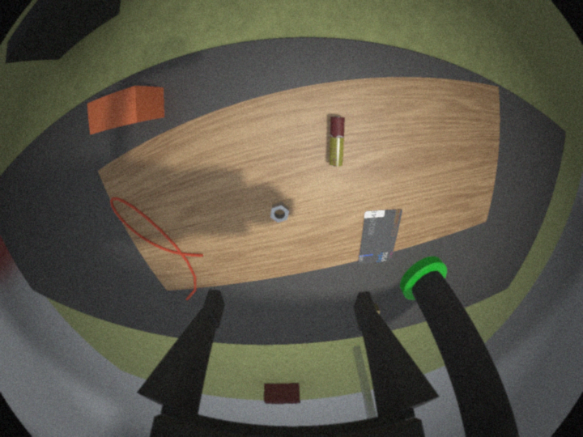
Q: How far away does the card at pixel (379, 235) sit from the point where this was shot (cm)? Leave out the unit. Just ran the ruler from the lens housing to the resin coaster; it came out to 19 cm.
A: 26.5
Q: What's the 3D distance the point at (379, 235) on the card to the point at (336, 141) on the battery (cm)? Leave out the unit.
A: 14.3
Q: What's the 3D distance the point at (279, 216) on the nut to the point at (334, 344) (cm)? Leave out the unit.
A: 195.7
